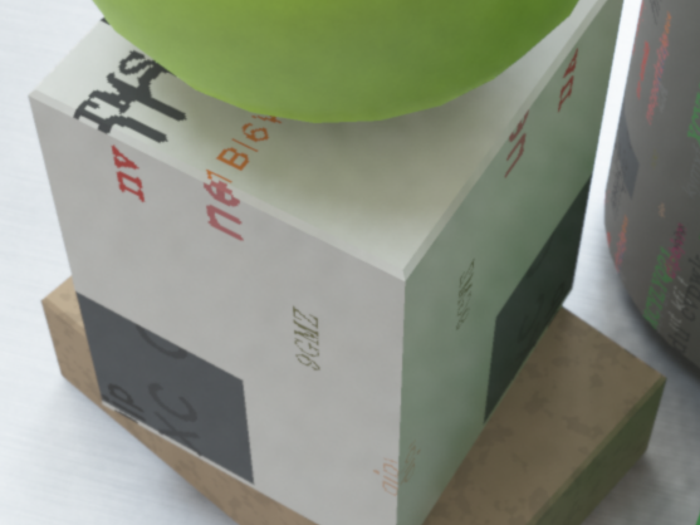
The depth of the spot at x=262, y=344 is 9 inches.
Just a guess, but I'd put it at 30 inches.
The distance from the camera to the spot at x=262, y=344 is 9 inches.
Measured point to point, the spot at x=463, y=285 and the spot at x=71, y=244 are 2 inches apart.
